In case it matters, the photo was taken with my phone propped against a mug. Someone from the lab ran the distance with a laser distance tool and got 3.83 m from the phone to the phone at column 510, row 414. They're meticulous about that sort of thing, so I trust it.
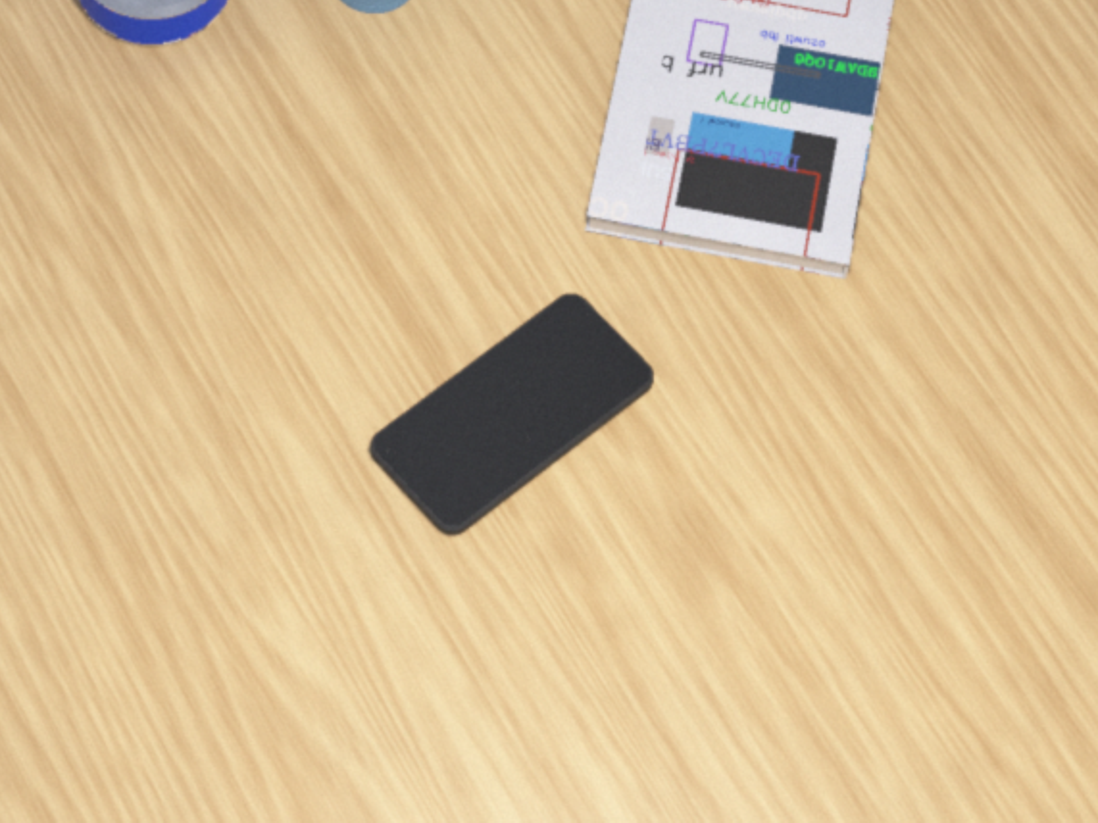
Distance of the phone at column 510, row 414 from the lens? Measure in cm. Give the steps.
Distance from the camera = 383.0 cm, as given
No estimate is needed, so the answer is 383.0 cm.
